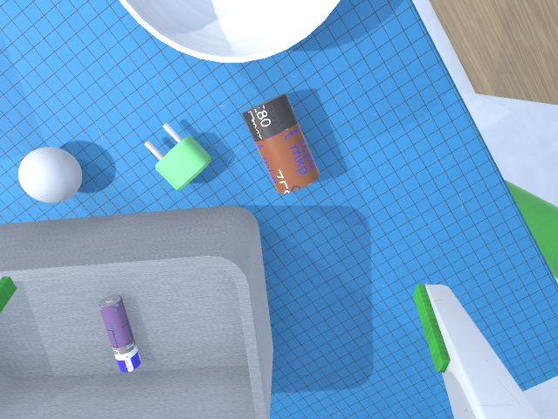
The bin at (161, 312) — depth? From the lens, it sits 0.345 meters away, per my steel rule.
0.345 meters
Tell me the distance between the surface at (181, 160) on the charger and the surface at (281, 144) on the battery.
0.071 meters
